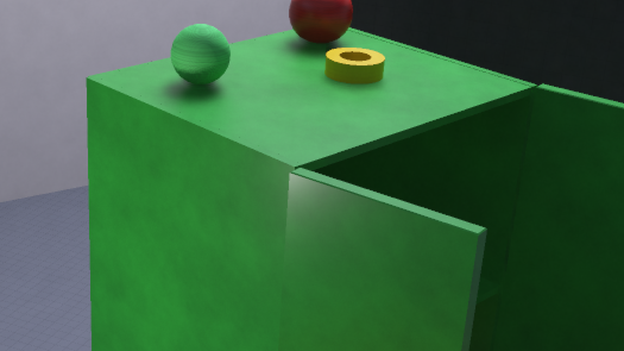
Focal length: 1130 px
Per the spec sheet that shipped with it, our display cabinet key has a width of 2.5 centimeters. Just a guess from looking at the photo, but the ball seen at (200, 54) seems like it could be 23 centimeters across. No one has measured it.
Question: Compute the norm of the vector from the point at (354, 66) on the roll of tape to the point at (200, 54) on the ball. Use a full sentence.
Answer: A string stretched from the point at (354, 66) on the roll of tape to the point at (200, 54) on the ball would measure 15.6 centimeters.

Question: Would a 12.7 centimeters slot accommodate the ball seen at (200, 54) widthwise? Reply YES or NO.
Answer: YES

